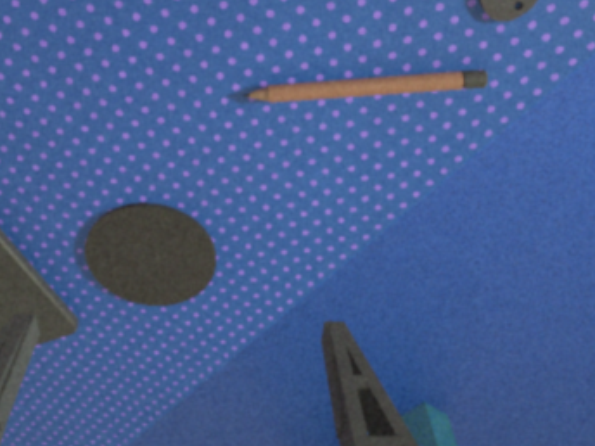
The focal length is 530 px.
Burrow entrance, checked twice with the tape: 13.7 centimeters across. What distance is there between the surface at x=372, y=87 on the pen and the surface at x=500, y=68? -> 6.6 centimeters
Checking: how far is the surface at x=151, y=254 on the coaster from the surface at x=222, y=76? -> 13.1 centimeters
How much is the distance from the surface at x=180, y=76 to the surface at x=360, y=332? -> 130.5 centimeters
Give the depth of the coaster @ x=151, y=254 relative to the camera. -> 33.8 centimeters
